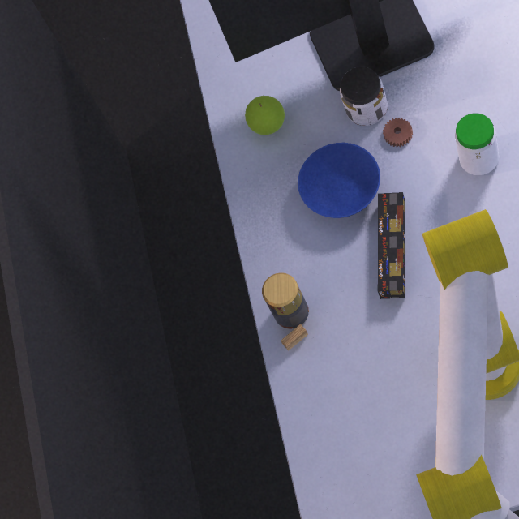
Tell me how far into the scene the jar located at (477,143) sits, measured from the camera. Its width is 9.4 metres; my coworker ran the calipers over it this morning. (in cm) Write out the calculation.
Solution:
9.4 metres can't be right, so I'll go by the picture.
Actual size ≈ 7.4 cm
Edges: (457, 147), (496, 140)
Size in pixels = √((496 - 457)² + (147 - 140)²) = 40 px
Focal length ≈ 1520 px
Distance from the camera = focal length · actual size / size in pixels = 1520 · 7.4 / 40 = 281.2 cm
